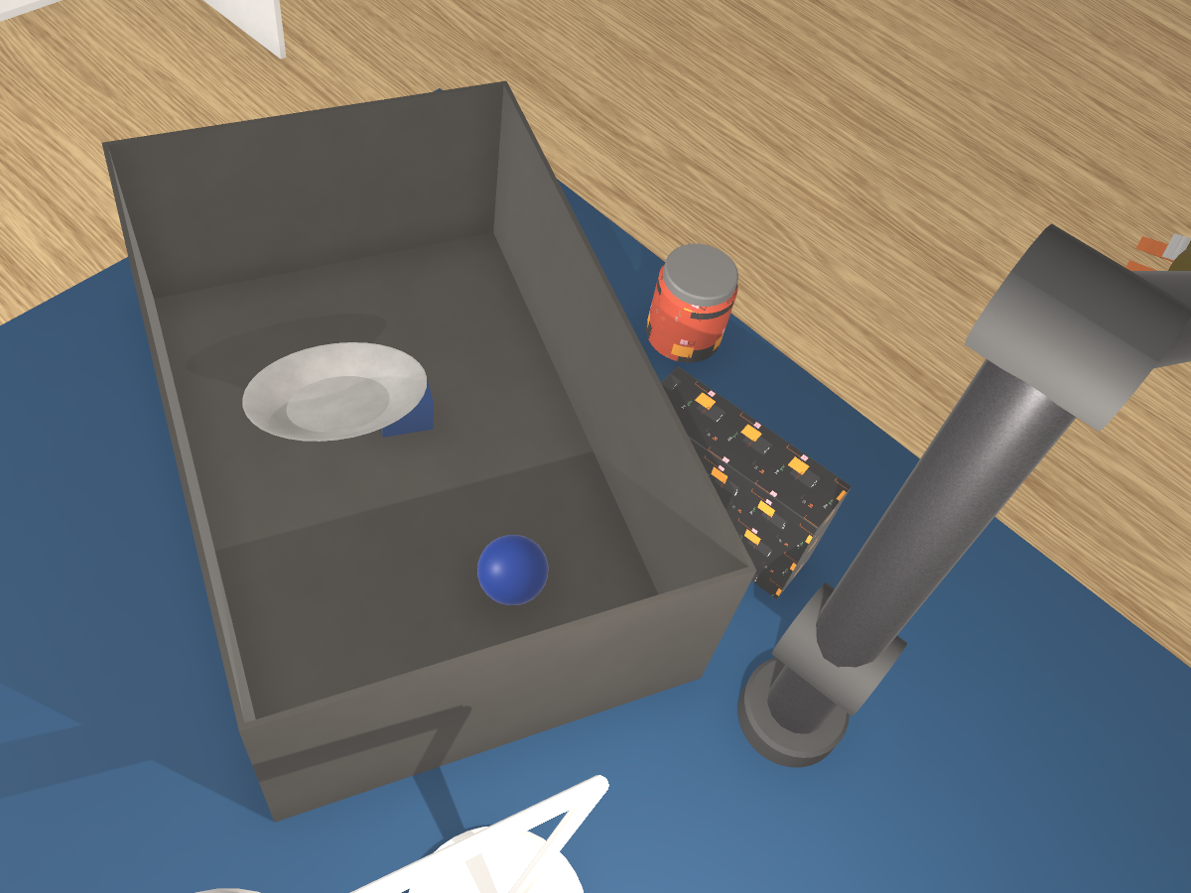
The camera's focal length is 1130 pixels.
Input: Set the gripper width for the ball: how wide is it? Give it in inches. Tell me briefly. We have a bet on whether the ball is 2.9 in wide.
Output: 2.5 in
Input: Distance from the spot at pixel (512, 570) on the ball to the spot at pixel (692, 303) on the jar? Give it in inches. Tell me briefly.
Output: That's roughly 14.1 in.
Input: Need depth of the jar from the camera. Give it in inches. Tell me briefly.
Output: Approximately 47.2 in.
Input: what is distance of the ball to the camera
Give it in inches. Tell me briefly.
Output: 40.9 in, roughly.
